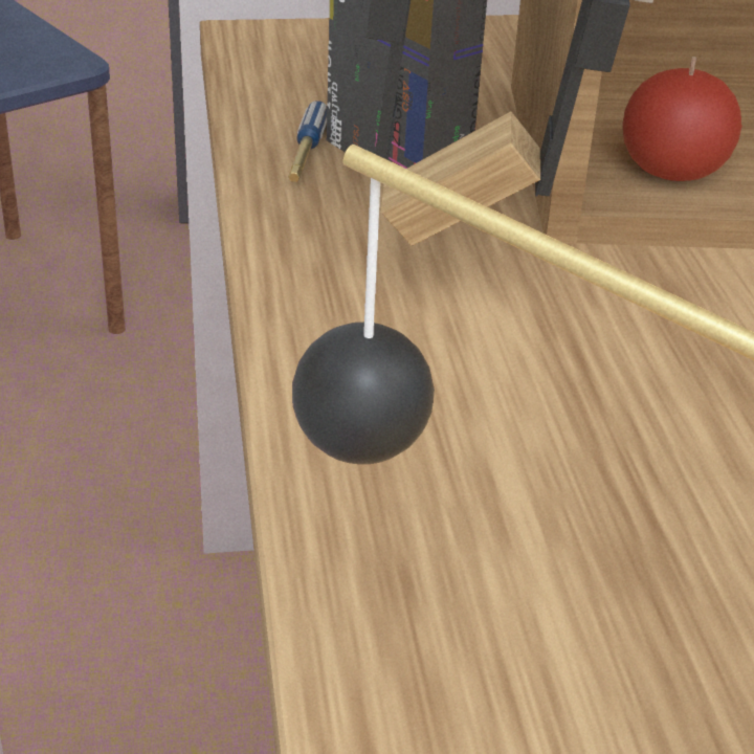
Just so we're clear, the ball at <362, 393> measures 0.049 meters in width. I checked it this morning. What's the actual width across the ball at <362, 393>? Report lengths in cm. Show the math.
Real span = 4.9 cm (as stated)
No estimate is needed, so the answer is 4.9 cm.
